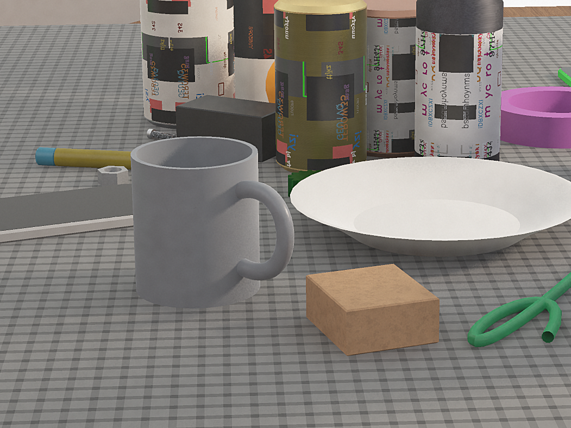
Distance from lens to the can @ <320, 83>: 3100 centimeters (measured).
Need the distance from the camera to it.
That 3100 centimeters doesn't fit this picture. I'd estimate 116.3 centimeters.
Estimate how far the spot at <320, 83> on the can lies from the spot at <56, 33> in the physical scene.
61.6 centimeters
